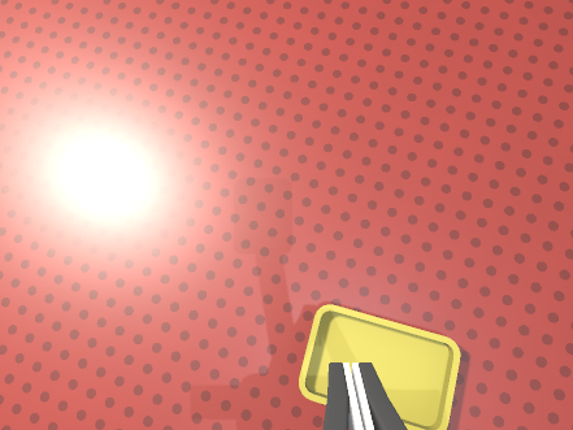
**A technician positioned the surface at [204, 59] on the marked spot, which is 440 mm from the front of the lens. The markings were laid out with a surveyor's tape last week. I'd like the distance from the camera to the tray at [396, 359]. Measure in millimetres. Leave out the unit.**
367

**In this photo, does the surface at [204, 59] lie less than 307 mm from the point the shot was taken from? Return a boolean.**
False

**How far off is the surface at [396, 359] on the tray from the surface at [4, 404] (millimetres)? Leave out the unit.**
349

